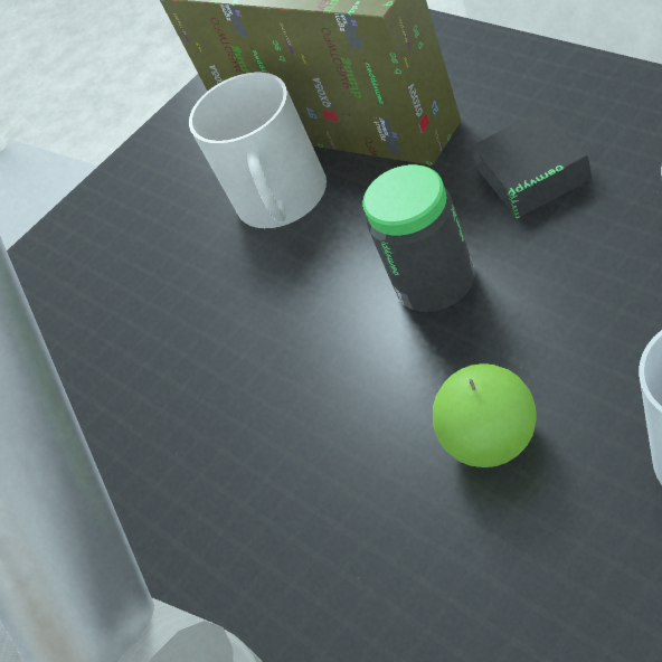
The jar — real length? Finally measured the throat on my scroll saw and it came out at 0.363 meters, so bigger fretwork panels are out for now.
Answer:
0.118 meters or so.
